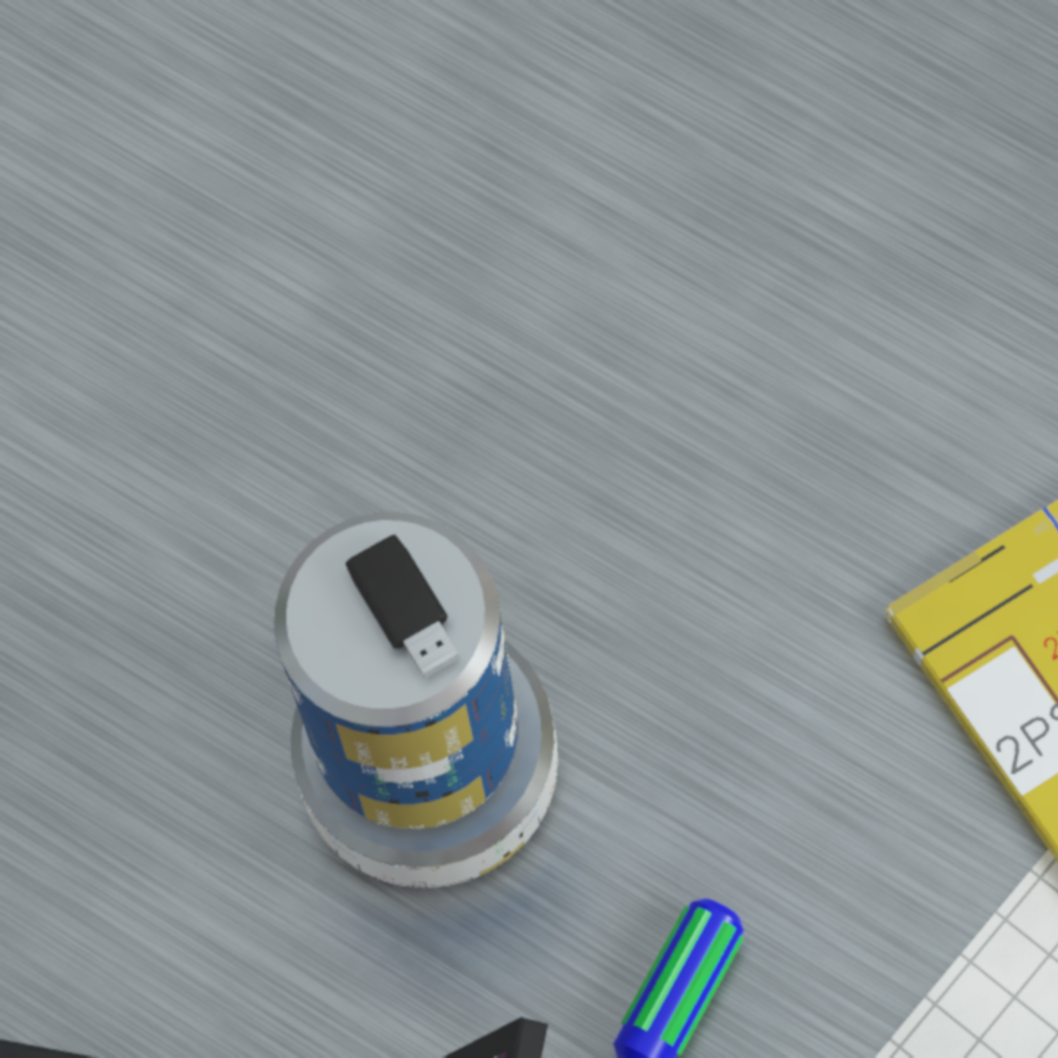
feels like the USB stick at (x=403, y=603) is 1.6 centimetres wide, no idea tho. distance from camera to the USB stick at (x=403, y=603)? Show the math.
True span ~ 1.8 cm
Edges: (378, 624), (432, 591)
Span in pixels = sqrt((432 - 378)**2 + (624 - 591)**2) = 63 px
Focal length ~ 3950 px
Distance = focal length * true span / span in pixels = 3950 * 1.8 / 63 = 112.9 cm
